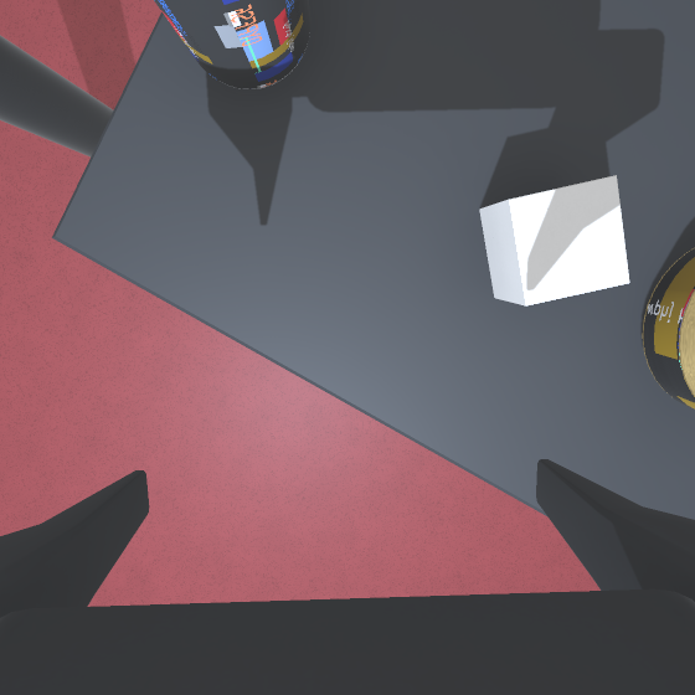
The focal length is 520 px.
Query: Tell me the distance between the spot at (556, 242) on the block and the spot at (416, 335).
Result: approx. 7.5 cm
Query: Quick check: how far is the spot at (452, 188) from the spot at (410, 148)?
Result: approx. 2.6 cm
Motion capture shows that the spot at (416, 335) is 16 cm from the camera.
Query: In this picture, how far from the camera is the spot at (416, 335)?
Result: 16 cm
